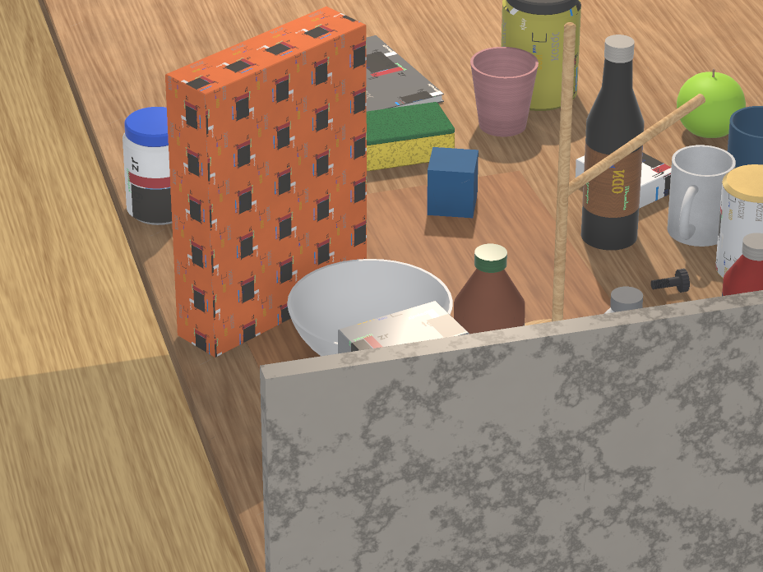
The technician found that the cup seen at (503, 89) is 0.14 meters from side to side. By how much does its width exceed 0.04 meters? It works out to 0.1 meters.
